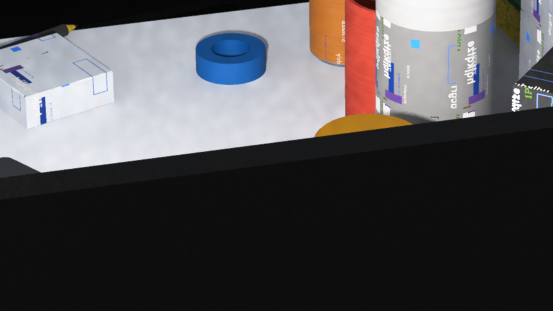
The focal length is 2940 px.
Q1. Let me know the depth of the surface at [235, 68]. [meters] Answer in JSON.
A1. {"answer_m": 2.38}

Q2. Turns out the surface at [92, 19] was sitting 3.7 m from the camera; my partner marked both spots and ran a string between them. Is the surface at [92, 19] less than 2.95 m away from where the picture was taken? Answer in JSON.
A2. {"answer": false}

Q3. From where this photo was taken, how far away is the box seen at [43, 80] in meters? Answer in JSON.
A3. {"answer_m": 2.34}

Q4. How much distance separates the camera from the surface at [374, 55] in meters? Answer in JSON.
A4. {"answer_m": 2.26}

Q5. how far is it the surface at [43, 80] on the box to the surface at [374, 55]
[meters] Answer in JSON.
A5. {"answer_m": 0.27}

